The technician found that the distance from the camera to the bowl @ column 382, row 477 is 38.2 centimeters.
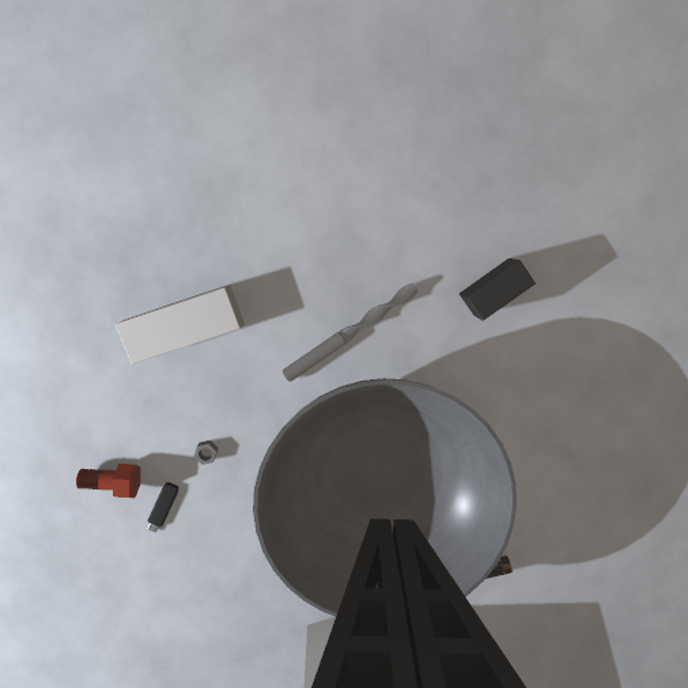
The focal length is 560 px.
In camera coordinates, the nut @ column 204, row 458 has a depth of 37.5 centimeters.
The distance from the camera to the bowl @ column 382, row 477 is 38.2 centimeters.
